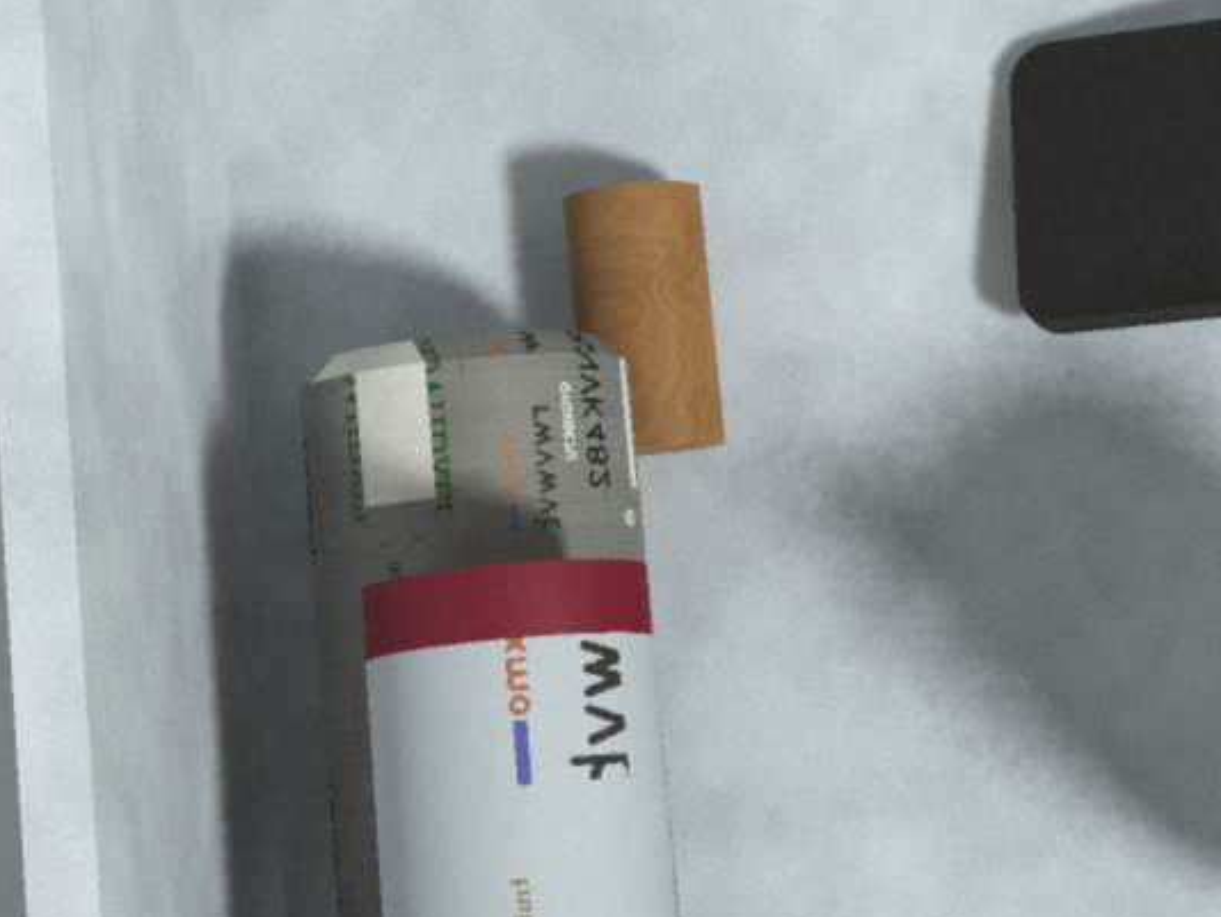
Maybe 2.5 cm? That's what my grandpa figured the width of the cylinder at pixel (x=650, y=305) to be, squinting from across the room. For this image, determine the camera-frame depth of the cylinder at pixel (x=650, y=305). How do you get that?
Physical size ≈ 3.4 cm
Edge pixels: (574, 325), (713, 311)
Apparent size = sqrt((713 - 574)^2 + (325 - 311)^2) = 140 px
Focal length ≈ 3220 px
Depth = focal length * physical size / apparent size = 3220 * 3.4 / 140 = 78.2 cm
